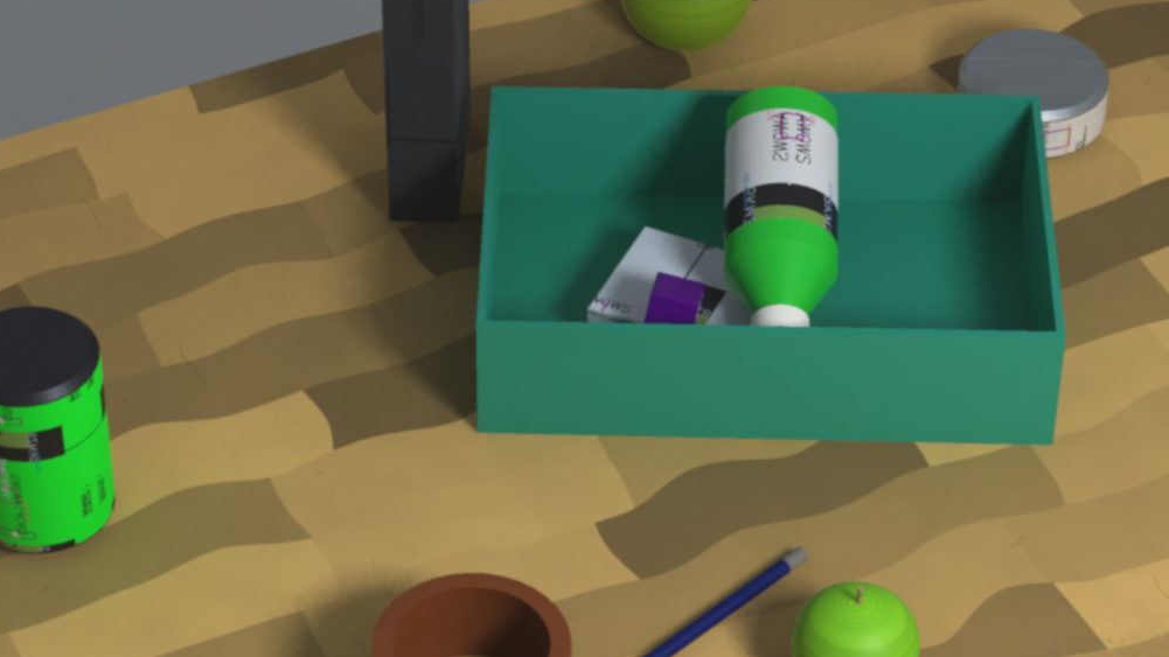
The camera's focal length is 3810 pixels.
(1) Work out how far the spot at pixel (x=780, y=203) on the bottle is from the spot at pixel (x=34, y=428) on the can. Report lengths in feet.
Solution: 1.3 ft.
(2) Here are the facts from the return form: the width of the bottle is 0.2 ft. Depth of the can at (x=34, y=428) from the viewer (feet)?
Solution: 6.3 ft.
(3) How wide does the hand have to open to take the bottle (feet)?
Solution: 0.2 ft.
